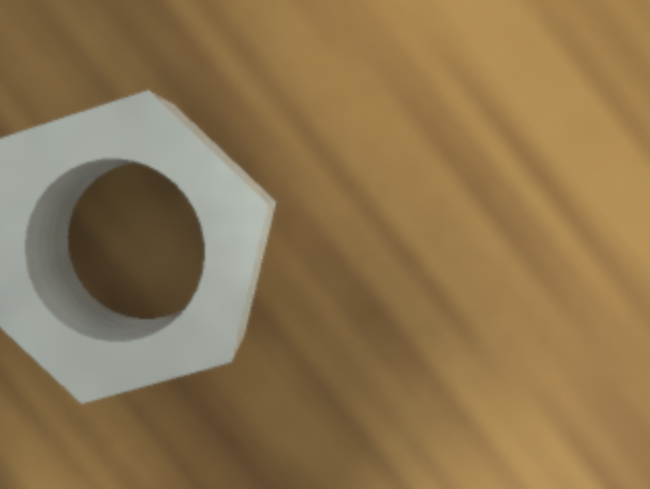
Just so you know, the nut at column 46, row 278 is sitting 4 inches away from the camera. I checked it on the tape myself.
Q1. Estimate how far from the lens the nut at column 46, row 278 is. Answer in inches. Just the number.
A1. 4

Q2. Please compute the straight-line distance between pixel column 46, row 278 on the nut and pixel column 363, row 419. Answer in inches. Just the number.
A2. 2

